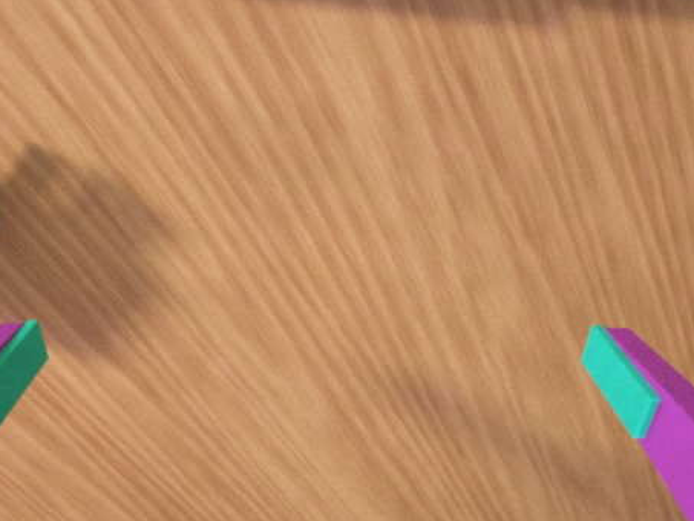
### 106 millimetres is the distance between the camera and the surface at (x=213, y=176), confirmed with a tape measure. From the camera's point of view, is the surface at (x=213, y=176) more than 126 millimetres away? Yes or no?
No.

